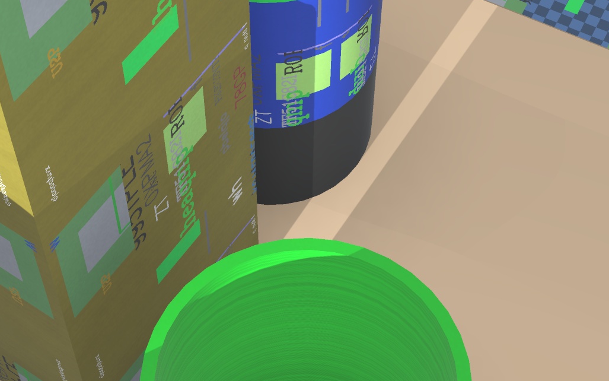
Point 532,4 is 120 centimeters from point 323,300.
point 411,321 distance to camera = 29 centimeters
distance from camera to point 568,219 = 38 centimeters
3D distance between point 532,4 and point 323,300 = 120 centimeters
